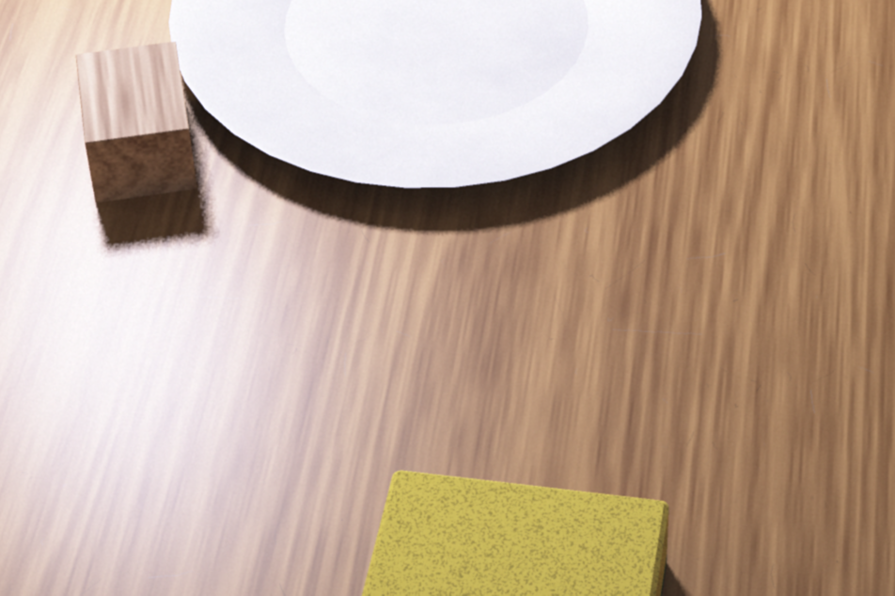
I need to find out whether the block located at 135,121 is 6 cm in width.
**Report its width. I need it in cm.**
Around 4 cm

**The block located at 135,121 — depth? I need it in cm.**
Around 113 cm

